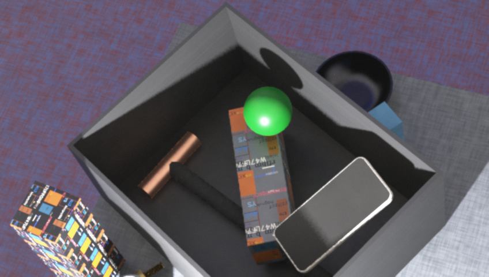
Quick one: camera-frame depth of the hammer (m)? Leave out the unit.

1.59

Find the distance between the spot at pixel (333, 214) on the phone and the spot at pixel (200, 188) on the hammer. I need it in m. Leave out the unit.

0.24

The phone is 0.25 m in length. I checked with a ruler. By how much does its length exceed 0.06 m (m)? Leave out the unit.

0.19

